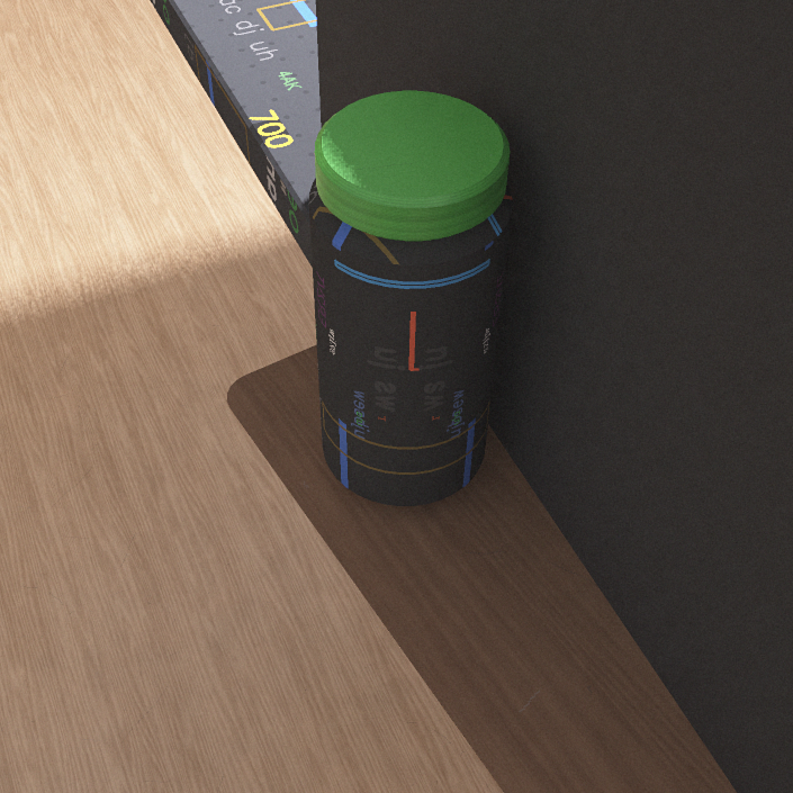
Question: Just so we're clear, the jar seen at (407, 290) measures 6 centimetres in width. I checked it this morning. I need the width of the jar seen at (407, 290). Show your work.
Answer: True size = 6.0 cm (as stated)
No estimate is needed, so the answer is 6.0 cm.
